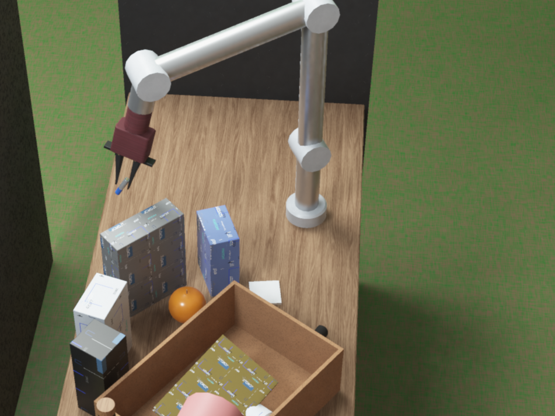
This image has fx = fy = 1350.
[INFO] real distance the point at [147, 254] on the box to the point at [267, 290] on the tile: 1ft
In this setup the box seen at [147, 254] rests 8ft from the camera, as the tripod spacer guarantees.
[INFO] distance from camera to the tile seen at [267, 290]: 8ft
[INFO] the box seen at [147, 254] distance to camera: 8ft
